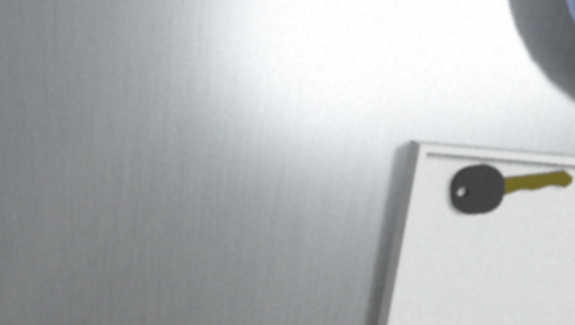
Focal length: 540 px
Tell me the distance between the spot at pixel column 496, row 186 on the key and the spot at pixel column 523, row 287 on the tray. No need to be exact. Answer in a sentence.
Going straight from the spot at pixel column 496, row 186 on the key to the spot at pixel column 523, row 287 on the tray covers 5 centimeters.
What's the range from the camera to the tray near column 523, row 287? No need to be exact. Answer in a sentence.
The z-distance from the camera to the tray near column 523, row 287 is 23 centimeters.
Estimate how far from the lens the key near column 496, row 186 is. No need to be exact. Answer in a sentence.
The key near column 496, row 186 has a depth from the camera of 22 centimeters.
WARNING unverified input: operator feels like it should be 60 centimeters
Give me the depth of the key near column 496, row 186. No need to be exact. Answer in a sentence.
The range from the camera to the key near column 496, row 186 is 22 centimeters.
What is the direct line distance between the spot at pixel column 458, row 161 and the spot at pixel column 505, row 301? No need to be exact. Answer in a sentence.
Going straight from the spot at pixel column 458, row 161 to the spot at pixel column 505, row 301 covers 7 centimeters.
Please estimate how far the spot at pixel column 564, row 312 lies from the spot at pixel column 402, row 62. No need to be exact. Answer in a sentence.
As the crow flies, the spot at pixel column 564, row 312 to the spot at pixel column 402, row 62 is 13 centimeters.
